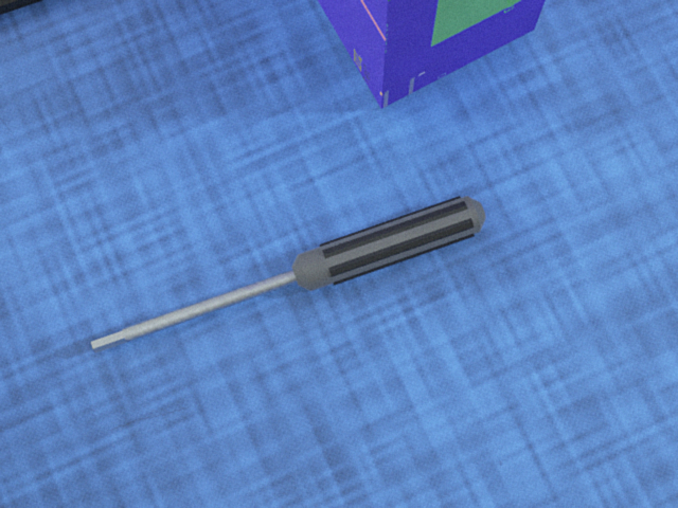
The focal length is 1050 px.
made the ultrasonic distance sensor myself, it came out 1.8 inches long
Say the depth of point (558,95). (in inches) 13
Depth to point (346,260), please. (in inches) 12.1
